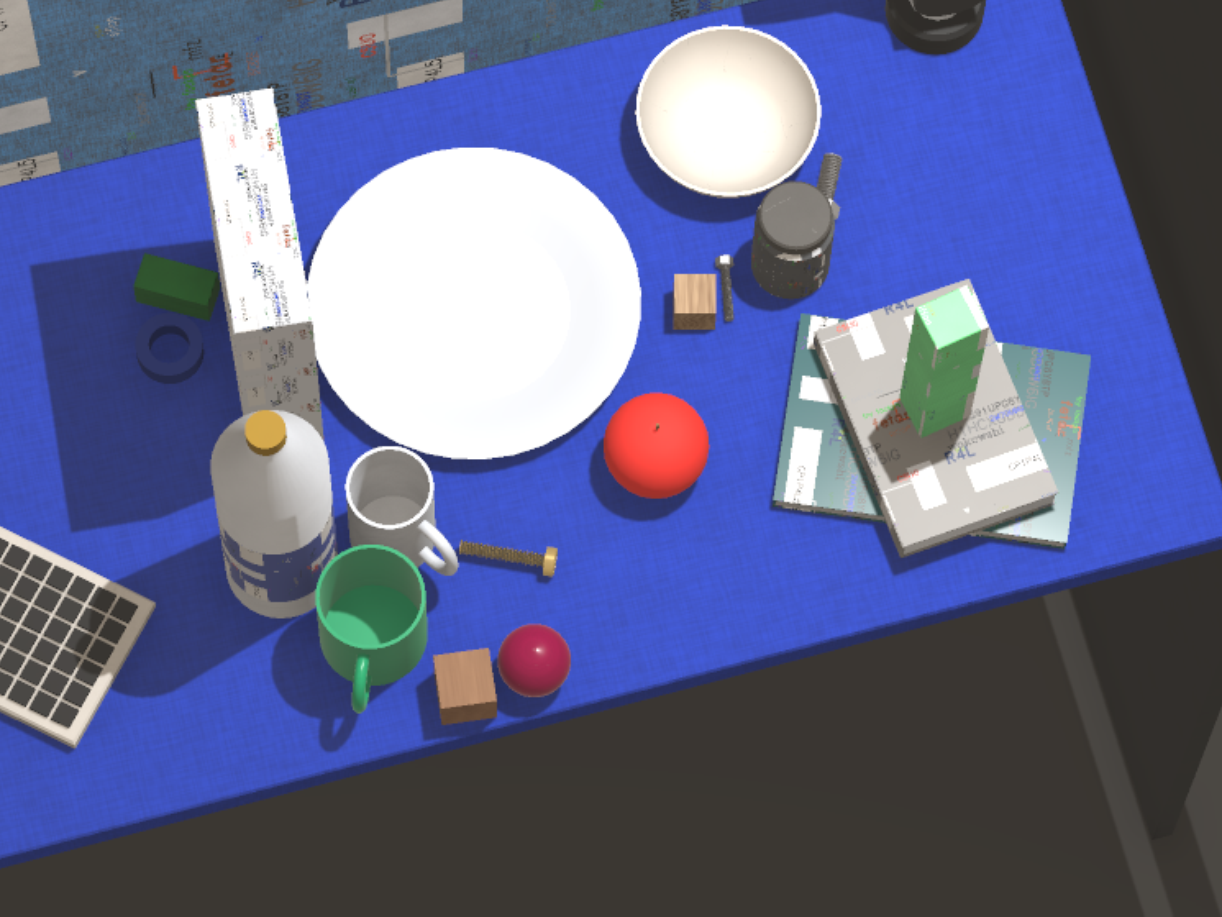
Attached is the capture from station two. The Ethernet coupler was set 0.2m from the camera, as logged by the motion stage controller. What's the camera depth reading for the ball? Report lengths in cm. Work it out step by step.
Physical size ≈ 5.3 cm
Edges: (509, 684), (558, 635)
Size in pixels = √((558 - 509)² + (684 - 635)²) = 69 px
Focal length ≈ 5710 px
Distance from the camera = focal length × physical size / size in pixels = 5710 × 5.3 / 69 = 438.6 cm
